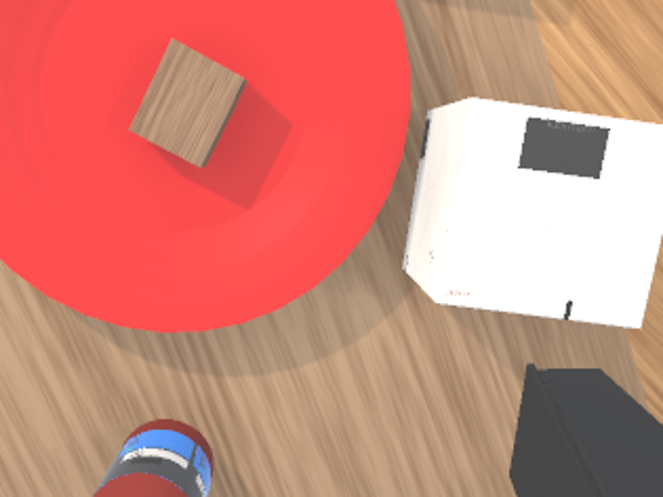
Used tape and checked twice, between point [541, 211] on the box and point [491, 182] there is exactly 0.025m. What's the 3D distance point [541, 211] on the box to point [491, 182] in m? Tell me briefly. Using the given value, 0.025m.
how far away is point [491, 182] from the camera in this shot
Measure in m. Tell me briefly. 0.293m from the camera.
